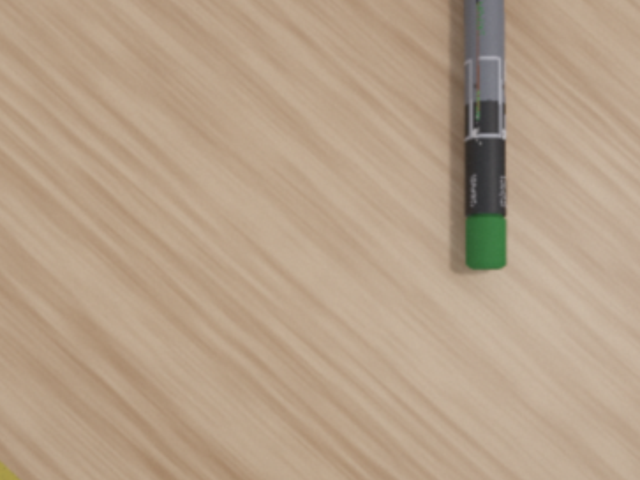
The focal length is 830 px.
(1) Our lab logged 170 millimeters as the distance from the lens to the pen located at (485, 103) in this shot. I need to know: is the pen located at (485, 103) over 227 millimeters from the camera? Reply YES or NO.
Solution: NO
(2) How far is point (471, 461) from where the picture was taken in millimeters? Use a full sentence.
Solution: The z-distance from the camera to point (471, 461) is 168 millimeters.
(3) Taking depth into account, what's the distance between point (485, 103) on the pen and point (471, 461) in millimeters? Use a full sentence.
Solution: The segment joining point (485, 103) on the pen and point (471, 461) has a length of 72 millimeters.
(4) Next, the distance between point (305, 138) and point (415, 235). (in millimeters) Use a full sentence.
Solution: The vector from point (305, 138) to point (415, 235) has a length of 30 millimeters.
